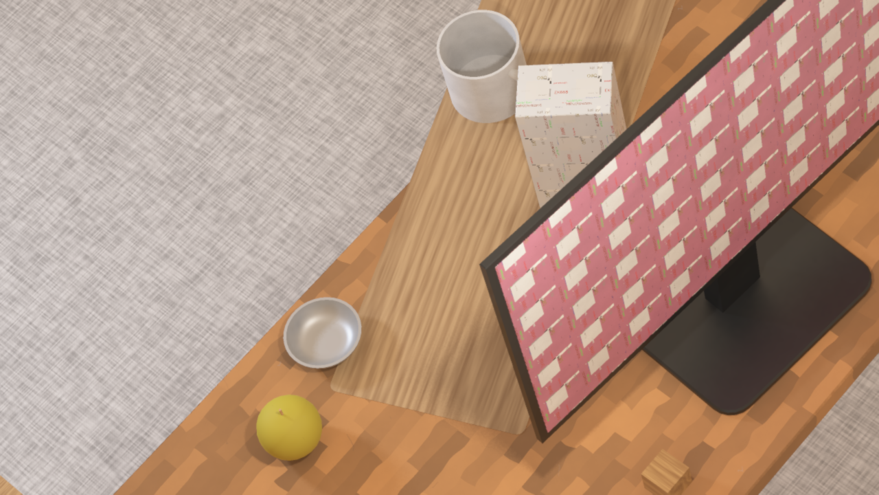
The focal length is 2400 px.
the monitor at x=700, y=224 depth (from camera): 2.2 metres
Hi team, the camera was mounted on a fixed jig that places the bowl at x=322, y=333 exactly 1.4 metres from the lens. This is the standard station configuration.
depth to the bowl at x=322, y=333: 1.4 metres
